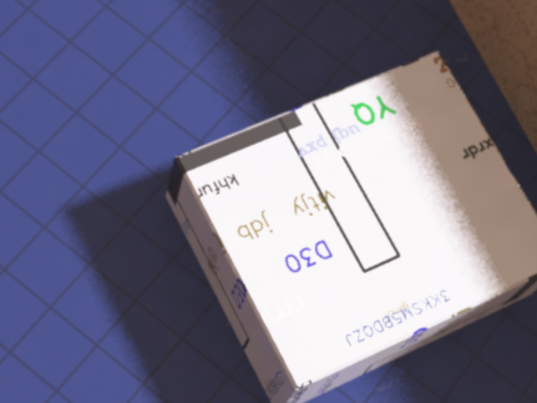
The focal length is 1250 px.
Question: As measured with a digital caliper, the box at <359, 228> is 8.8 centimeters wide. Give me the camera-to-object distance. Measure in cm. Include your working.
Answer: Actual span ≈ 8.8 cm (your figure)
Opposite edges: (214, 291), (499, 156)
Span in pixels = √((499 - 214)² + (291 - 156)²) = 315 px
Distance = focal length · actual span / span in pixels = 1250 · 8.8 / 315 = 34.9 cm
